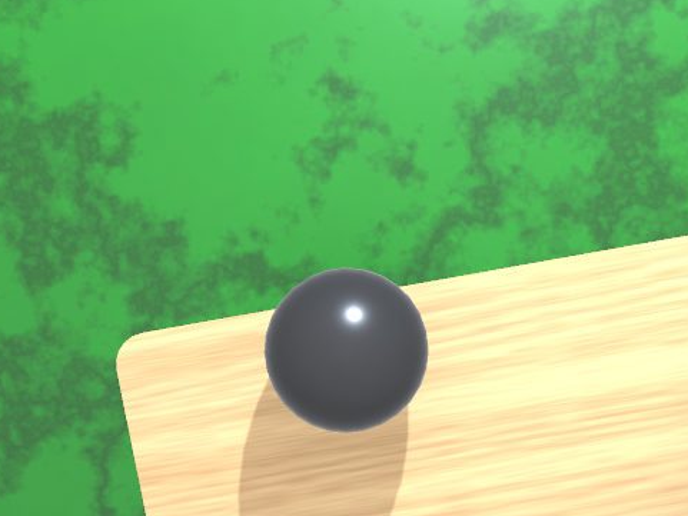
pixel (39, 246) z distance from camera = 0.308 m
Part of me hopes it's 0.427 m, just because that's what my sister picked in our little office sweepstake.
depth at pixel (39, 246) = 0.308 m
